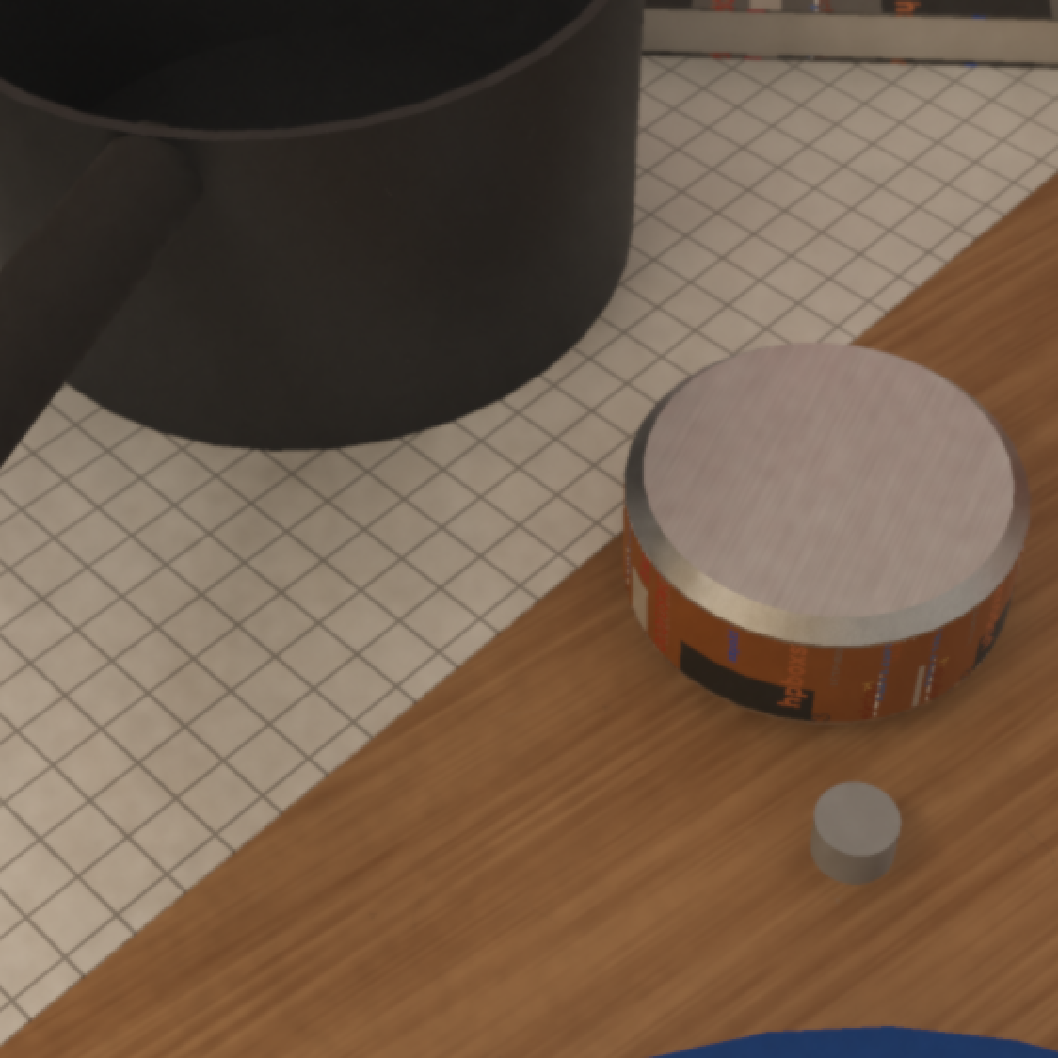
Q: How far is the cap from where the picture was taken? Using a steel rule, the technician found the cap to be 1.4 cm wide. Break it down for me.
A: Physical size ≈ 1.4 cm (from the question)
Opposite edges: (813, 825), (896, 841)
Size in the image = √((896 − 813)² + (841 − 825)²) = 85 px
Focal length ≈ 2010 px
Distance = focal length × physical size / size in the image = 2010 × 1.4 / 85 = 33.1 cm
